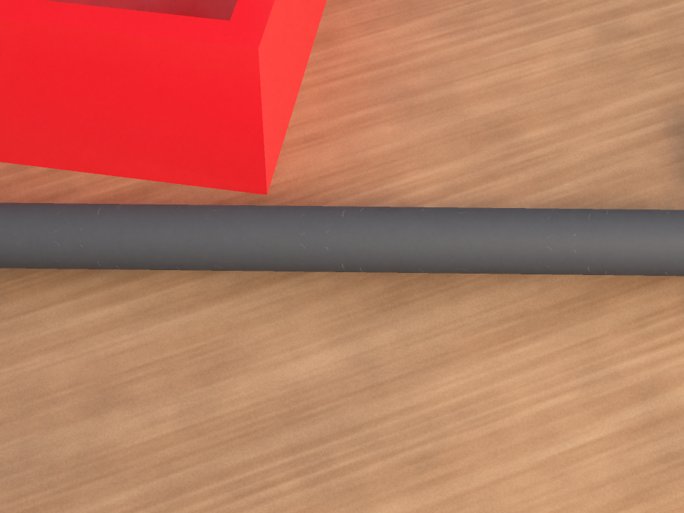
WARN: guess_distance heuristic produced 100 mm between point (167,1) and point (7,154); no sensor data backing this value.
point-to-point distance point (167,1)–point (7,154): 116 mm
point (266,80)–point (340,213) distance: 59 mm
